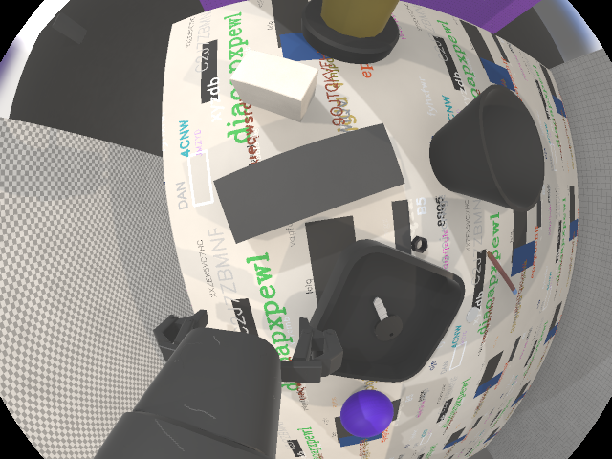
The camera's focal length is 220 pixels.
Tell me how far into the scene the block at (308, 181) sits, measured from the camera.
0.134 m
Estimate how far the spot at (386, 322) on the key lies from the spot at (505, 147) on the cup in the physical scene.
0.19 m
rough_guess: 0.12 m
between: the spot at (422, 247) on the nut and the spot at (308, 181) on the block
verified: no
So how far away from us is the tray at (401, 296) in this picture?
0.172 m
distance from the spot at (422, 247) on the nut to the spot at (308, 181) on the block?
0.113 m
